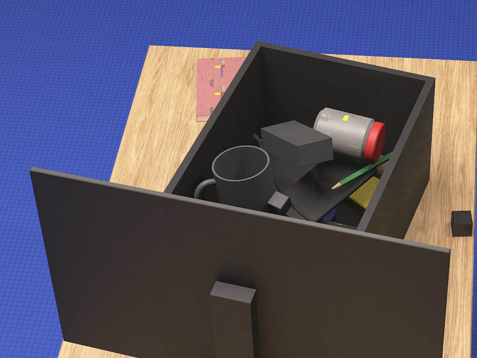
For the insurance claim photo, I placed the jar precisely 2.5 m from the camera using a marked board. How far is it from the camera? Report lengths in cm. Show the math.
Depth ≈ 250.0 cm (as stated)
So the depth is 250.0 cm.
